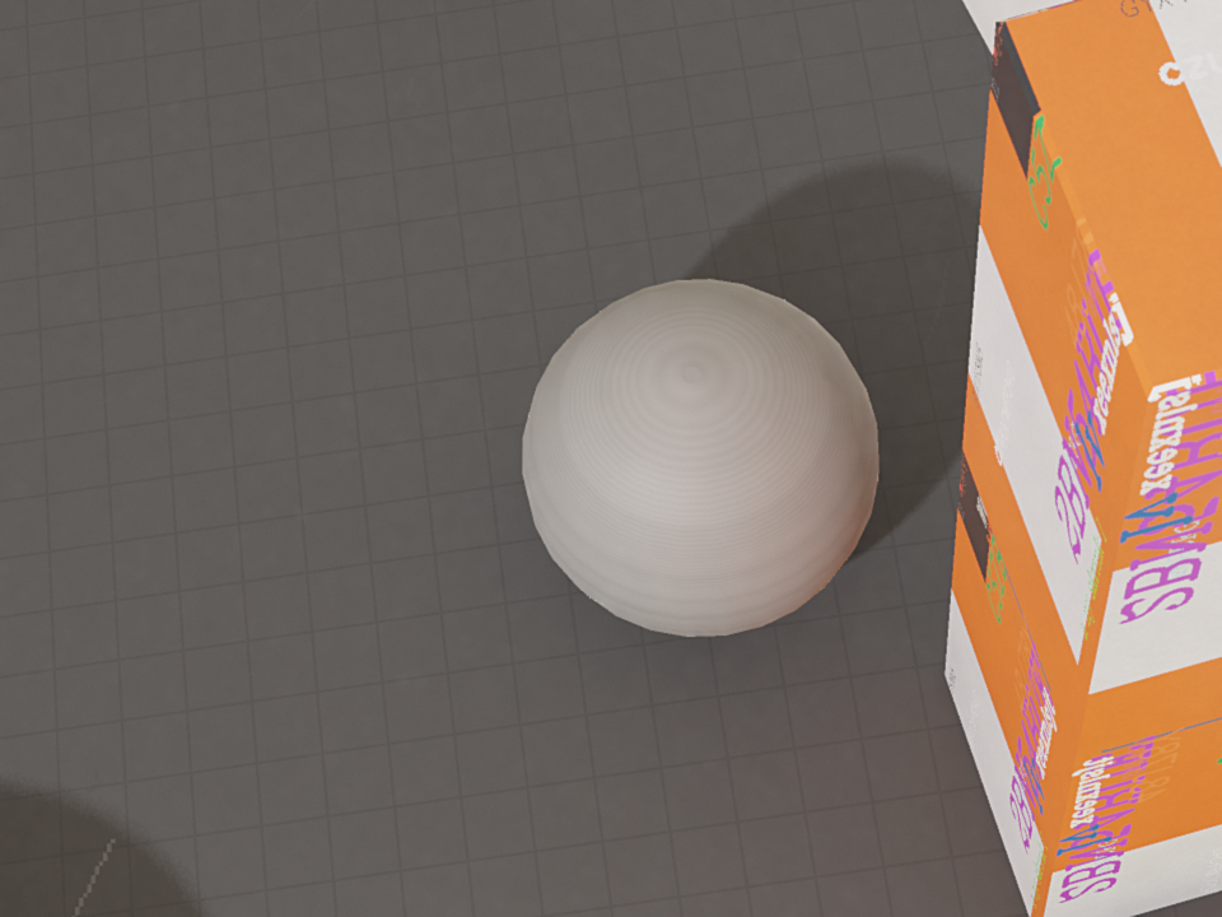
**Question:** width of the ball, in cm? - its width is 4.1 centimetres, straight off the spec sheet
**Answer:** You said it's 4.1 centimetres.

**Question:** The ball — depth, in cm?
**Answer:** It's 32 centimetres away.

